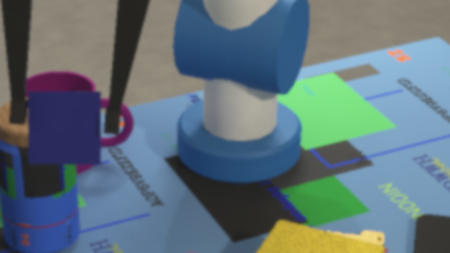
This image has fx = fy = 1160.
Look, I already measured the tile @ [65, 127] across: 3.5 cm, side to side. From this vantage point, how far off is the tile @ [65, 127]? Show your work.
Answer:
Real size: about 3.5 cm (from the question)
Opposite edges: (29, 127), (99, 127)
Size in the image = 99 - 29 = 70 px
Distance = focal length * real size / size in the image = 1160 * 3.5 / 70 = 58.0 cm
